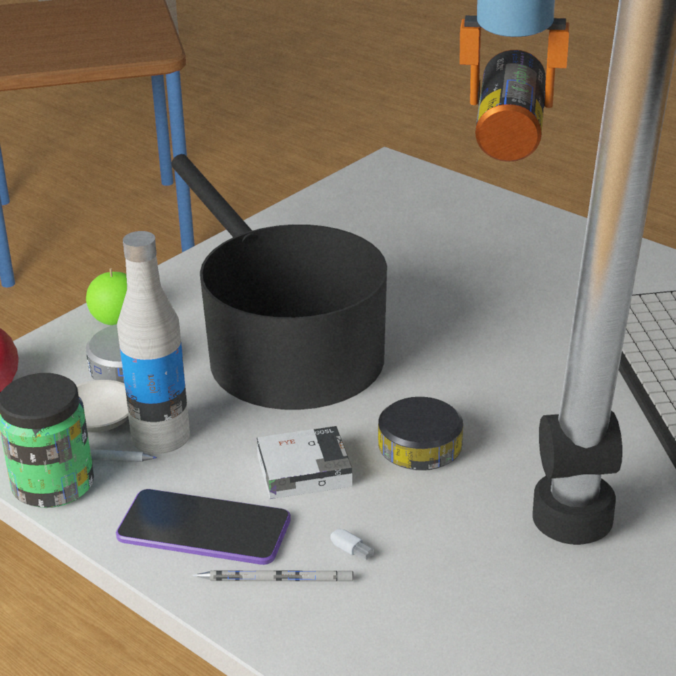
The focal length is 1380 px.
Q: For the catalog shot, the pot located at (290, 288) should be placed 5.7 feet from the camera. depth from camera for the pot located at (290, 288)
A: 5.2 feet
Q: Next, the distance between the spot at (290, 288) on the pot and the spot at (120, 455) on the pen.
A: 1.1 feet
